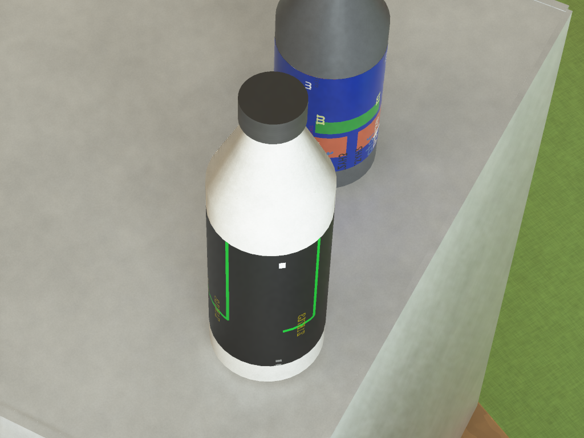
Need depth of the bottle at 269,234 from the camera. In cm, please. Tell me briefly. Somewhere near 69.6 centimeters.
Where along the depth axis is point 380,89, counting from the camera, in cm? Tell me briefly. About 83.4 centimeters from the camera.
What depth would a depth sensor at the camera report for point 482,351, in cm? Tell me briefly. Roughly 122.6 centimeters.
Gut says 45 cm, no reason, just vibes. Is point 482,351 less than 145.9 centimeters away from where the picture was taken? Yes
